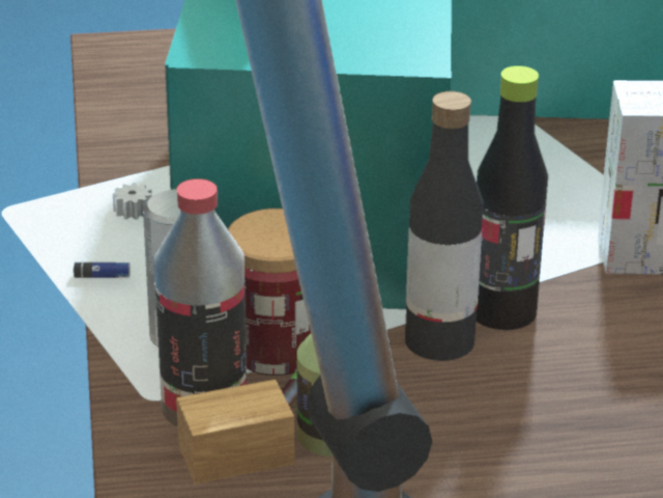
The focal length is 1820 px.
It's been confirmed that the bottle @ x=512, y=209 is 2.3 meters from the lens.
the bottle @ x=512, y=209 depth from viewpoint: 2.3 meters.
